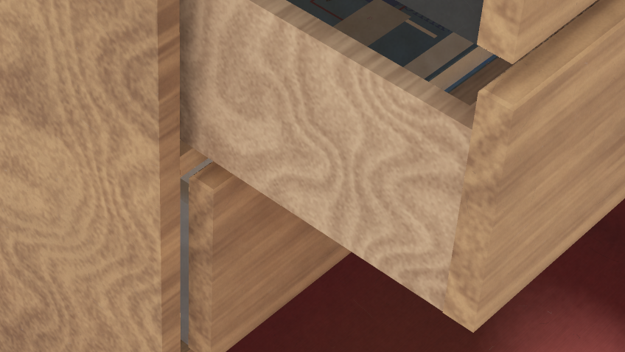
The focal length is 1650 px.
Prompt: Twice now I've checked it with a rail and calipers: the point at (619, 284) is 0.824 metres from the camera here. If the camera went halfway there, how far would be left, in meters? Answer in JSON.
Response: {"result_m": 0.412}

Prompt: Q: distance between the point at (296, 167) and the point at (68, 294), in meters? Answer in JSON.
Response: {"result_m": 0.159}

